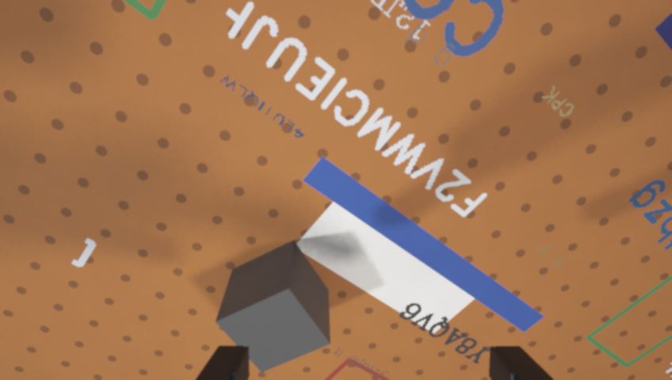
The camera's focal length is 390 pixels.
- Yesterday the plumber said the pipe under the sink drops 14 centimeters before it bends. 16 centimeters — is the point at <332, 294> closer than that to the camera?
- no
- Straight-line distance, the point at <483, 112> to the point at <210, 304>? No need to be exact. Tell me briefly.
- Just about 16 centimeters.
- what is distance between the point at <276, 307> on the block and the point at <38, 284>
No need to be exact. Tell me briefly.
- Around 12 centimeters, point to point.
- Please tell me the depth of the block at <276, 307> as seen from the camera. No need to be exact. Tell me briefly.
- Maybe 16 centimeters.
